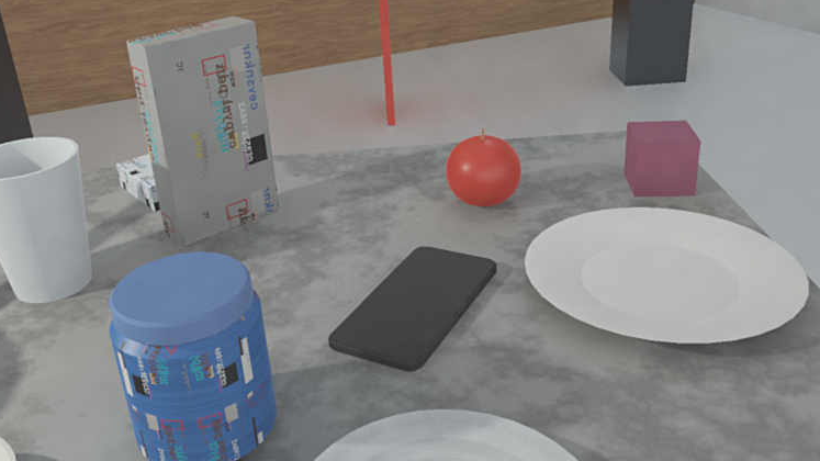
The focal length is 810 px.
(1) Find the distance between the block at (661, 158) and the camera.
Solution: About 72.5 cm.
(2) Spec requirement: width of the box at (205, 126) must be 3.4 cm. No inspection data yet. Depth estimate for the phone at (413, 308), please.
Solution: About 59 cm.
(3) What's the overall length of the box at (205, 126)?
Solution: About 18.7 cm.
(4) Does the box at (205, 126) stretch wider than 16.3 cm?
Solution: No.
